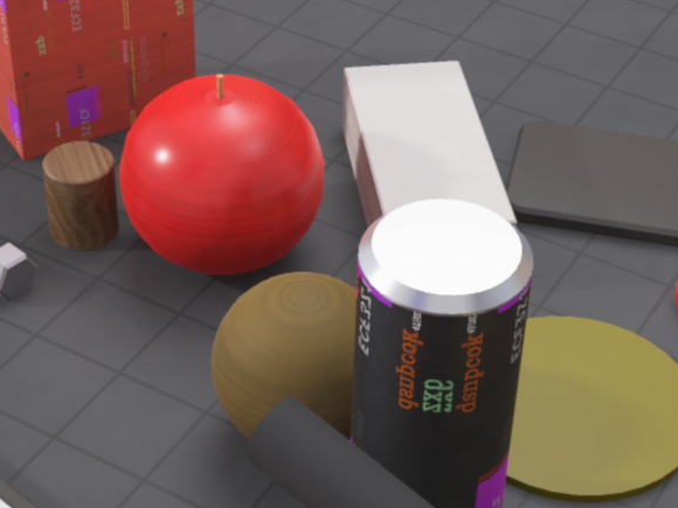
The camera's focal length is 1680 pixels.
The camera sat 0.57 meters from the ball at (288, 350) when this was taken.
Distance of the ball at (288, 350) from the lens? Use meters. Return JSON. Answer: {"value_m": 0.57}
